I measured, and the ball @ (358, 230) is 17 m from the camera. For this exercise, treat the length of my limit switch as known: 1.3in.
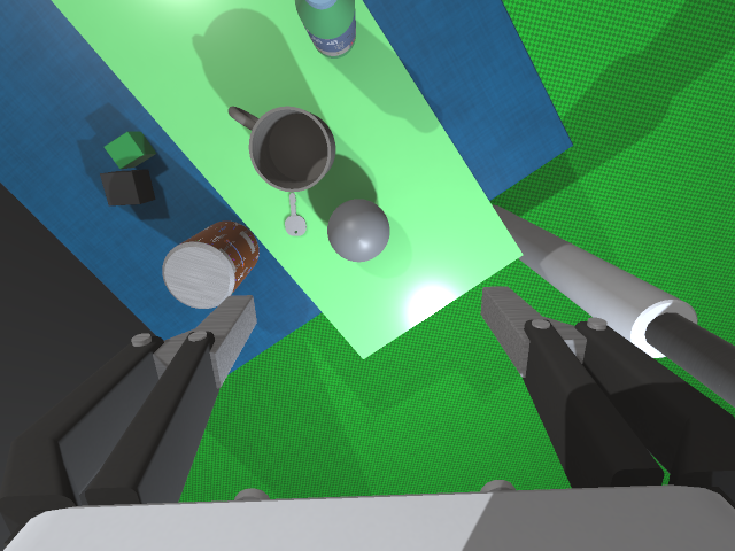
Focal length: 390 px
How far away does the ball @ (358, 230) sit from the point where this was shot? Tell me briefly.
That 17 m doesn't fit this picture. I'd estimate 16.6in.
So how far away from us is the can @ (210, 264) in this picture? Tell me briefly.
The camera is 15.5in from the can @ (210, 264).
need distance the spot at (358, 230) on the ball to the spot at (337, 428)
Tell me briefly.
It's about 49.8in.
